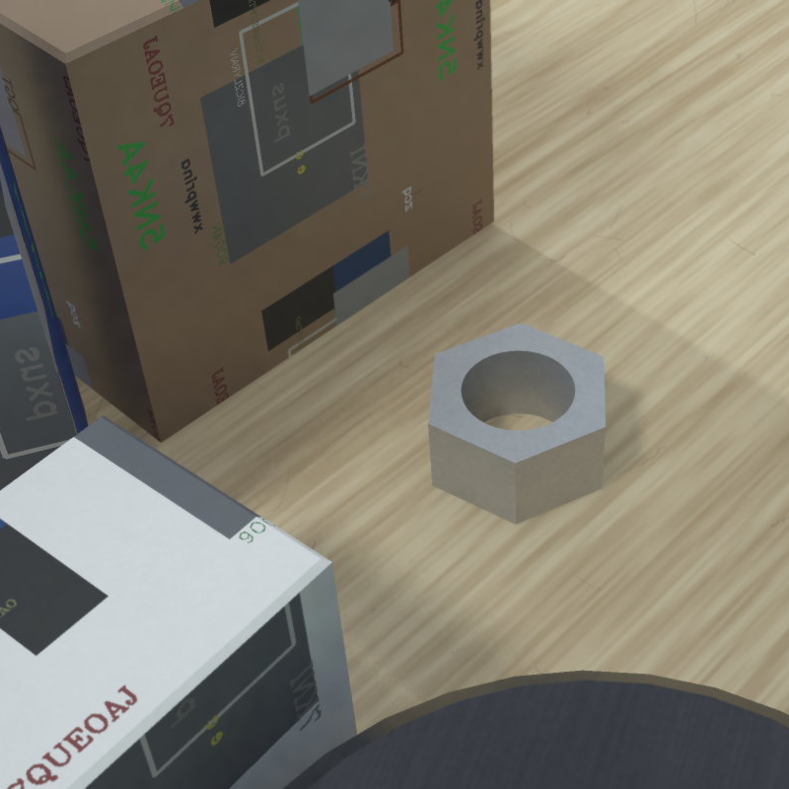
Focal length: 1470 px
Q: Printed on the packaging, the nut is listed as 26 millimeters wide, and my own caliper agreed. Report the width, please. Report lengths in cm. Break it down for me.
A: Real size ≈ 2.6 cm, as given
So the width is 2.6 cm.
